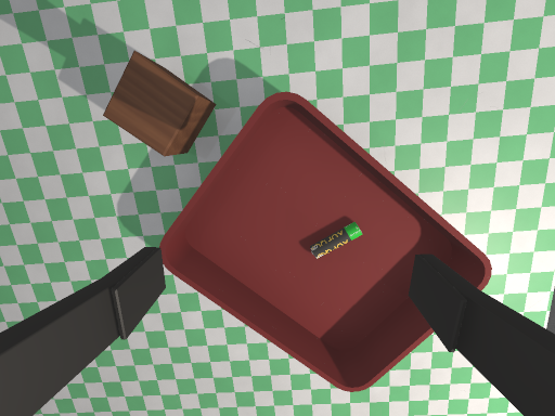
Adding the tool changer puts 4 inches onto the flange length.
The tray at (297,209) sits 10 inches from the camera.
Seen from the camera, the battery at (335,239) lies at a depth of 10 inches.
